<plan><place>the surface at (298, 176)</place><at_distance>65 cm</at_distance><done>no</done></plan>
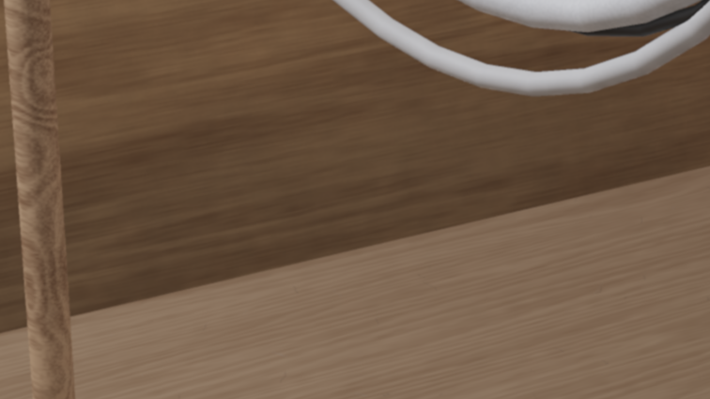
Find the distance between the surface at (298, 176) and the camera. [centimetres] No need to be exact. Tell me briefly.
The surface at (298, 176) sits about 108 cm away.
